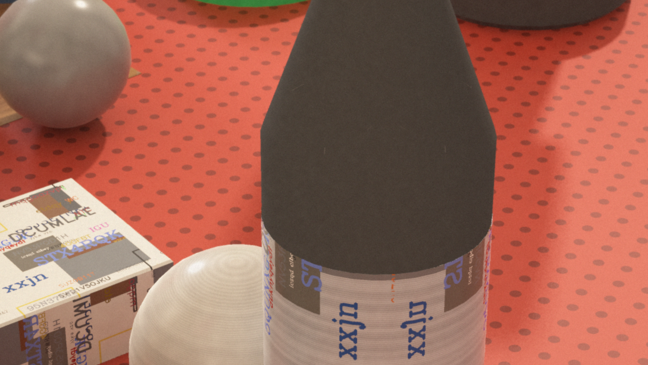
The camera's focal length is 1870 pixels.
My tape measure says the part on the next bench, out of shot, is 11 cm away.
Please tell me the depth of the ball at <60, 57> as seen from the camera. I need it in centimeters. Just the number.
72.4

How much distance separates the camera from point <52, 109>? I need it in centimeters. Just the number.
73.4

